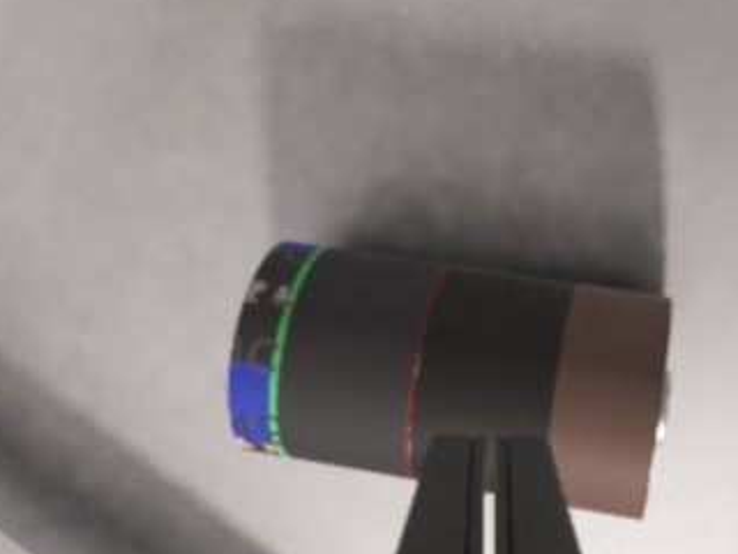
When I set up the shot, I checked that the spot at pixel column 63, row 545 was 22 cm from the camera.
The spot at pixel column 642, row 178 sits 18.4 cm from the camera.
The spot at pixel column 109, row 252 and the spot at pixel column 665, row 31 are 11.6 cm apart.
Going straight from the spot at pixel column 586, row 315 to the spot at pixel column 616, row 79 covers 4.5 cm.
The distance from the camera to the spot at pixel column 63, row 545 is 22 cm.
